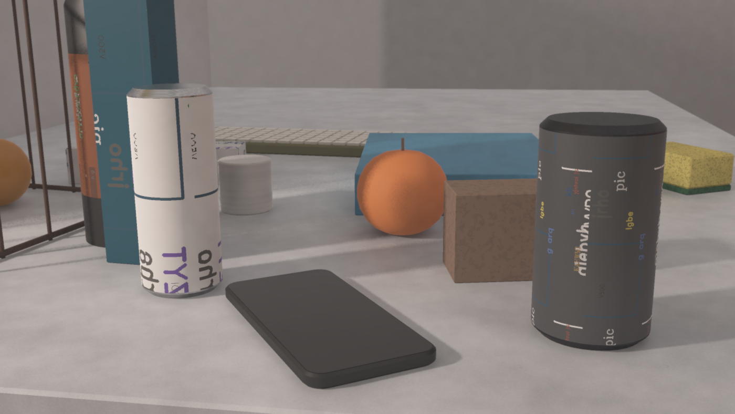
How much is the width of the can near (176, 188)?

5.1 centimetres

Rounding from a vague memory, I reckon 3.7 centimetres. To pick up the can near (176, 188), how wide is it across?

5.1 centimetres

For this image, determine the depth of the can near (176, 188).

48.8 centimetres

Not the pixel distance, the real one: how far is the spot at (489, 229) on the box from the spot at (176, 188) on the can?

20.5 centimetres

